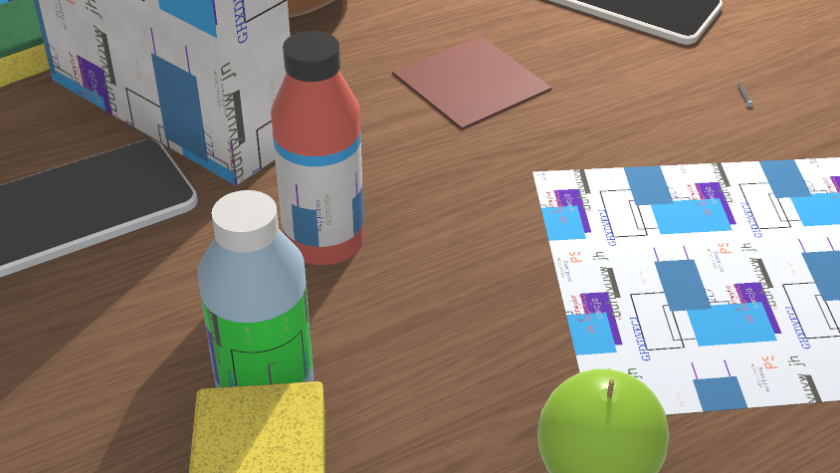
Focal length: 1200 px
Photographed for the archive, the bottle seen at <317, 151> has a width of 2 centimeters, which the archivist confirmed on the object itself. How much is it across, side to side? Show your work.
Actual size ≈ 2.0 cm (from the question)
There's nothing to calculate: the width is 2.0 cm.
